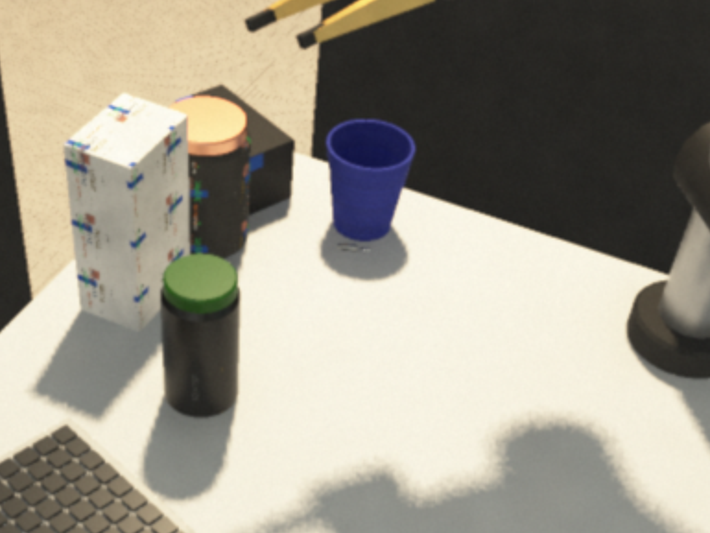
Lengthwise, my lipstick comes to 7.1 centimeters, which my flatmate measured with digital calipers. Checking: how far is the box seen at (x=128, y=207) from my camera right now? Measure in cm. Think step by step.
Actual span ≈ 21.2 cm
Endpoints: (124, 94), (129, 327)
Span in pixels = √((129 − 124)² + (327 − 94)²) = 233 px
Focal length ≈ 1190 px
Depth = focal length × actual span ÷ span in pixels = 1190 × 21.2 ÷ 233 = 108.3 cm
